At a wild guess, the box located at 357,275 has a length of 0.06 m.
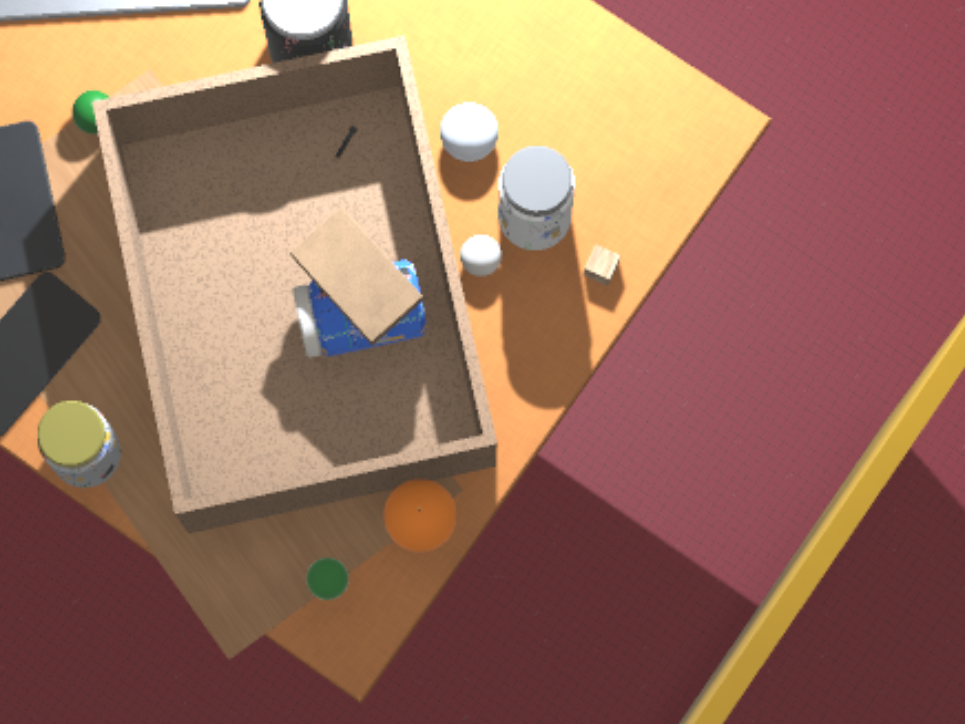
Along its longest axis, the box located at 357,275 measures 0.11 m.
